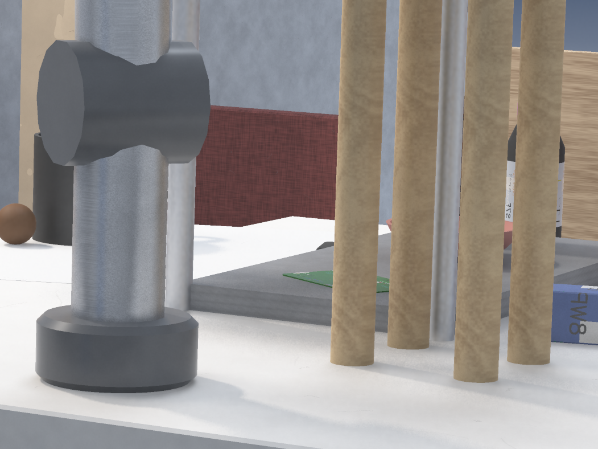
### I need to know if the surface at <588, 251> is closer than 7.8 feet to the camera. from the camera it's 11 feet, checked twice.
No

